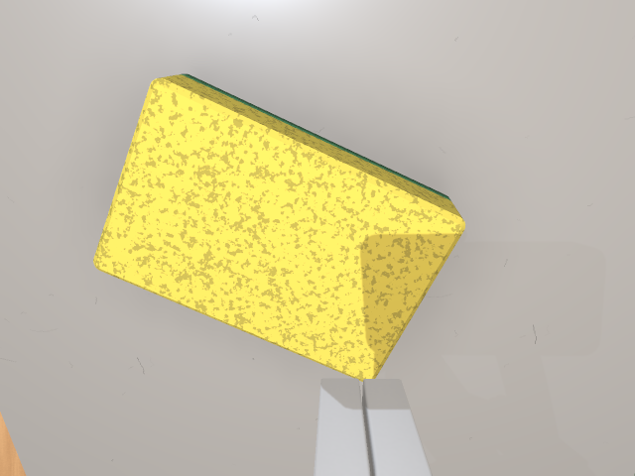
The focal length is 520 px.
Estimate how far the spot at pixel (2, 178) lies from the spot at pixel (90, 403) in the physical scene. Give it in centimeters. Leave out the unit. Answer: 11.1
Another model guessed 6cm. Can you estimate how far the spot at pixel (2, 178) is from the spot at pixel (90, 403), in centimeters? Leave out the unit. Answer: 11.1
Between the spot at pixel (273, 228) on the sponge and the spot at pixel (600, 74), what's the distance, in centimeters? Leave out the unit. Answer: 12.8
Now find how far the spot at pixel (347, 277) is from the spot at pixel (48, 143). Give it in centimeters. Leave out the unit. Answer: 13
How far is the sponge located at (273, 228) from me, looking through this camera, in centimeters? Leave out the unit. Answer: 18
